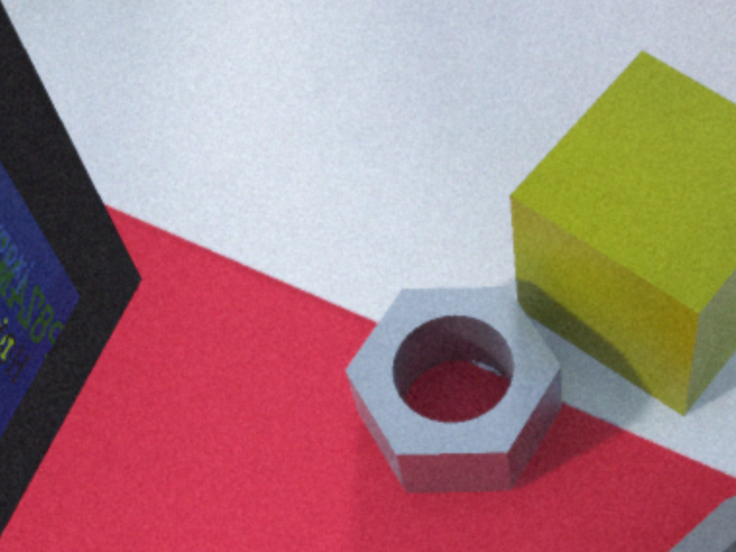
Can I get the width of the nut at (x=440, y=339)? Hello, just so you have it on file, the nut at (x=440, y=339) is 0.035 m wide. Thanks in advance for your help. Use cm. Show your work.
Actual span = 3.5 cm (as stated)
No estimate is needed, so the answer is 3.5 cm.
